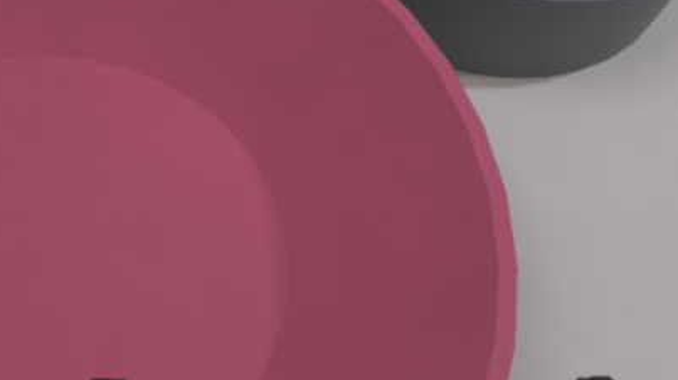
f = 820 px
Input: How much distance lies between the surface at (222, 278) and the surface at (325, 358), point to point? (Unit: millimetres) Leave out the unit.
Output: 22
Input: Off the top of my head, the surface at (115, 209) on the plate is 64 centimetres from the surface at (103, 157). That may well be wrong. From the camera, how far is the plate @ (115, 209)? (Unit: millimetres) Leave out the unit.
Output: 139
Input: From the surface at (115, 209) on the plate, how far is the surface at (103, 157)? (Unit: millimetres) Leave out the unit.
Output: 11
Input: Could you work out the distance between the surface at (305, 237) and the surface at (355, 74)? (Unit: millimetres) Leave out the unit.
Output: 30
